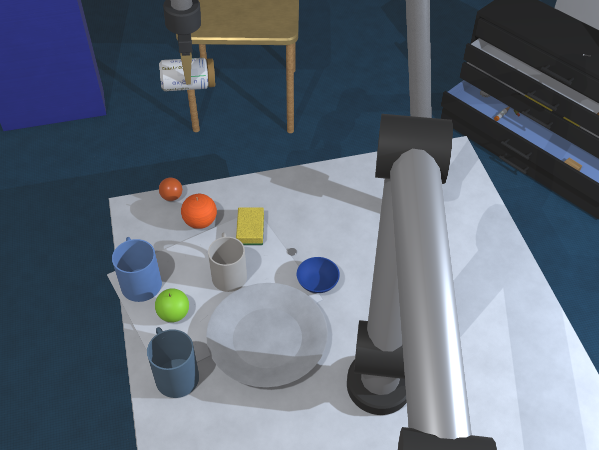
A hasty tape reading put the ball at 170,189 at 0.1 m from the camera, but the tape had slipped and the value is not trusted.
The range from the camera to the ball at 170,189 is 1.8 m.
